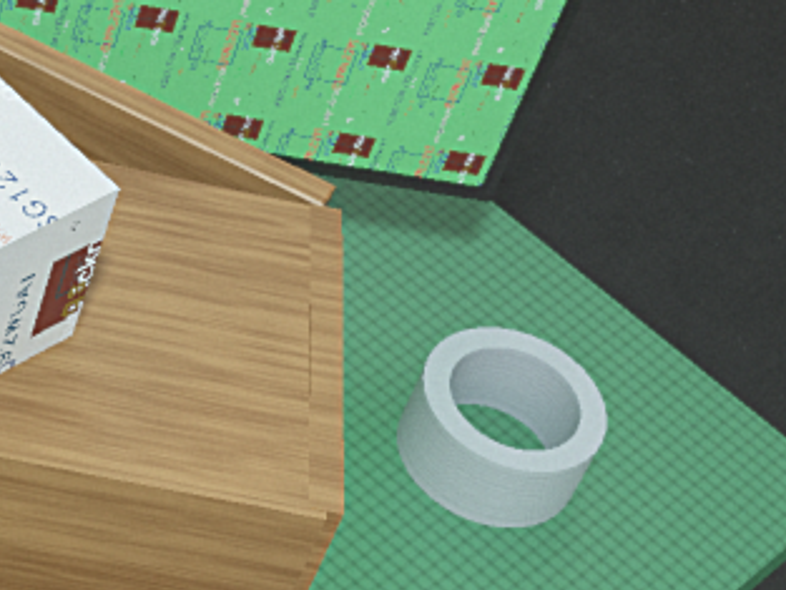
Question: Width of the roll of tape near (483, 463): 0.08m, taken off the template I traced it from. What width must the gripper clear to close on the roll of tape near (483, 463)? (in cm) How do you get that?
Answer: Real size ≈ 8.0 cm (as stated)
There's nothing to calculate: the width is 8.0 cm.
